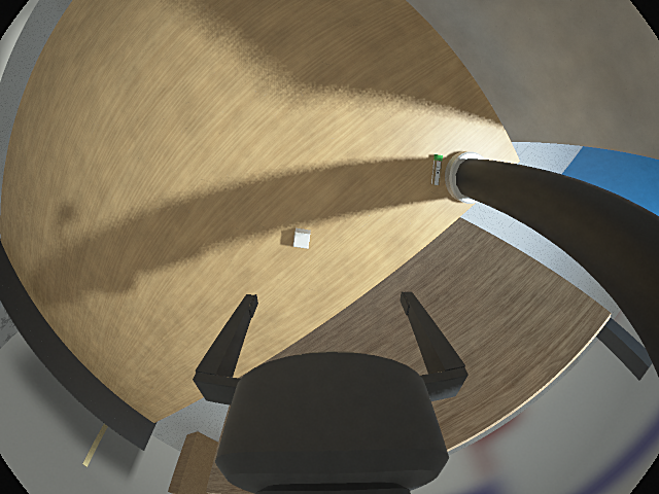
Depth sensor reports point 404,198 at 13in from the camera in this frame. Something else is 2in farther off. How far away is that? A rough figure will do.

15in.

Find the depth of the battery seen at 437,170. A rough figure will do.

About 12in.

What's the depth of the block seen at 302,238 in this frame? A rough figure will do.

About 13in.

